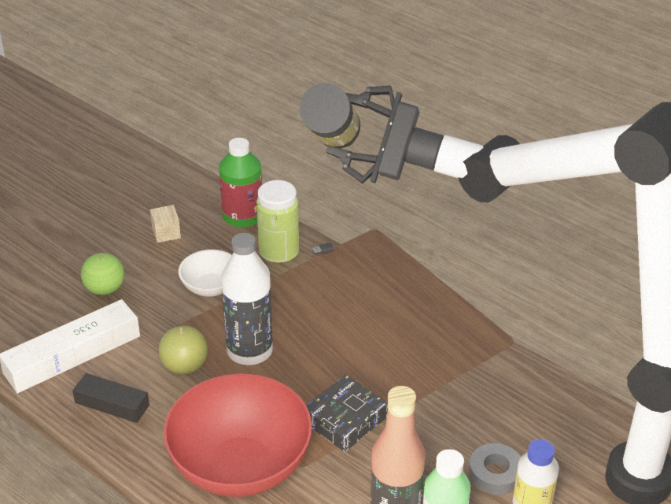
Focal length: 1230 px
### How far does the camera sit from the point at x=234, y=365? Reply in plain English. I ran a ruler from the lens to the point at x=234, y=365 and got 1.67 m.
The camera is separated from the point at x=234, y=365 by 1.67 m.

